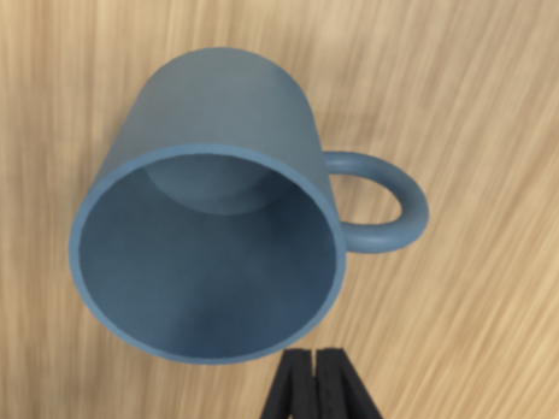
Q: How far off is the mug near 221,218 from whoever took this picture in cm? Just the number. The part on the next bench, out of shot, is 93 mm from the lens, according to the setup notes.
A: 26.1
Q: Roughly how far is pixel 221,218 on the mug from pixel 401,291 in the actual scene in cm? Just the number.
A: 11
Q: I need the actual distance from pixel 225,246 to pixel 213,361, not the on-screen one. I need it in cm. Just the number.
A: 6.5
